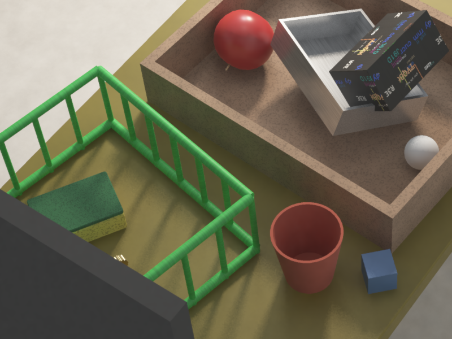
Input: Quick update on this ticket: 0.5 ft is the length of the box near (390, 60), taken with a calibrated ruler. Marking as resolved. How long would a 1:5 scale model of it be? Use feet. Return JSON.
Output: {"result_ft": 0.1}
